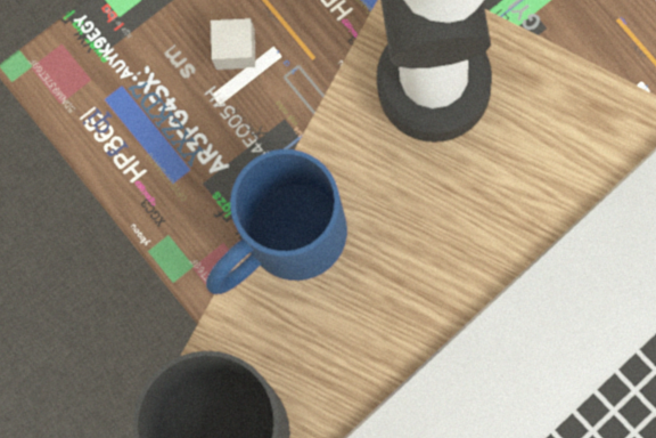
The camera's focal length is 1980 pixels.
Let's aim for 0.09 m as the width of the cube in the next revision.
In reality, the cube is 0.03 m wide.
